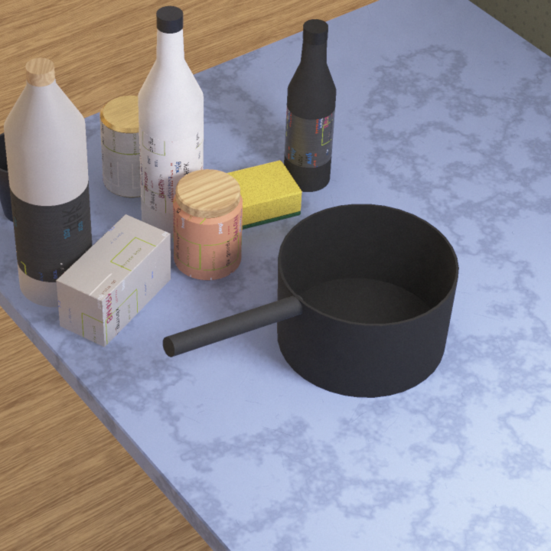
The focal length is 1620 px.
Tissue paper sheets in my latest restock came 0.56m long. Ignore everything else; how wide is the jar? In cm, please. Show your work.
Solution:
Distance ≈ 187.8 cm
Opposite edges: (173, 224), (241, 224)
Size in the image = 241 - 173 = 68 px
True size = distance * size in the image / focal length = 187.8 * 68 / 1620 = 7.9 cm
